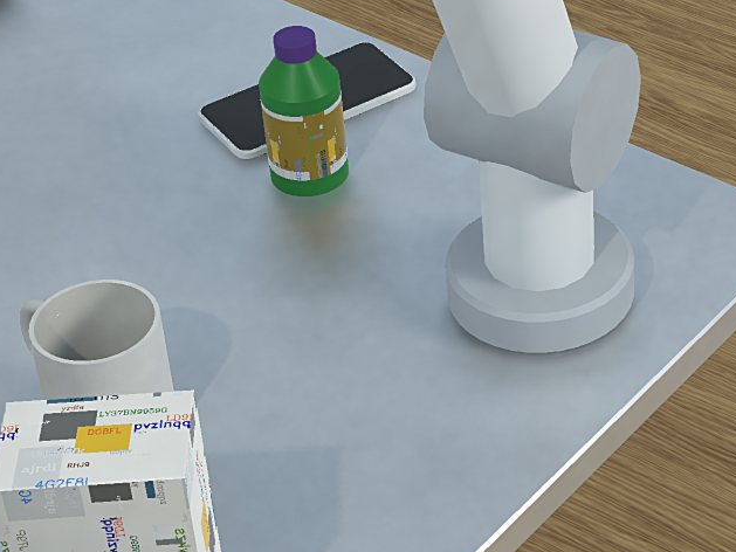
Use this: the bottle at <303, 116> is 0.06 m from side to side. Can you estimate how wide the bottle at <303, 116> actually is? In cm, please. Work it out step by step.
Real size: about 6.0 cm (given)
No estimate is needed, so the answer is 6.0 cm.
